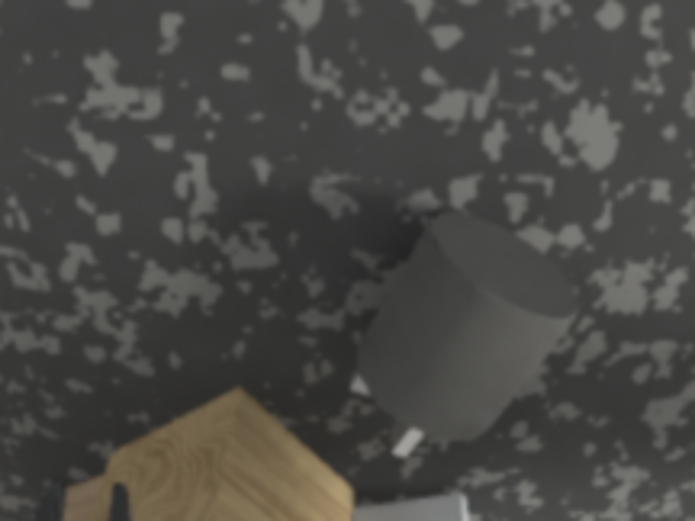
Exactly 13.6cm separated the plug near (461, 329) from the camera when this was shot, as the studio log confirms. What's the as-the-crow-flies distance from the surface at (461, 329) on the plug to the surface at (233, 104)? 7.1cm
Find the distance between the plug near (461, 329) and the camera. 13.6cm
